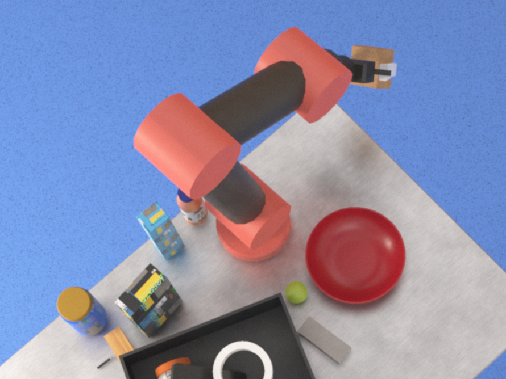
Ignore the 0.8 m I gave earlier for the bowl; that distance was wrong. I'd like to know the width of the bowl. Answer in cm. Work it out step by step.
Distance from the camera ≈ 217.1 cm
Opposite edges: (305, 255), (405, 255)
Apparent size = 405 - 305 = 100 px
Focal length ≈ 1230 px
True size = distance from the camera · apparent size / focal length = 217.1 · 100 / 1230 = 17.7 cm
